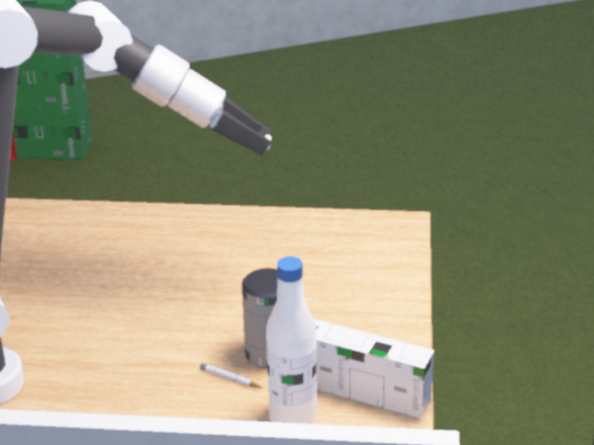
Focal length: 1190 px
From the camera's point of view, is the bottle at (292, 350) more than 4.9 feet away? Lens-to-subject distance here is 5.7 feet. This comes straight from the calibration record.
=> yes
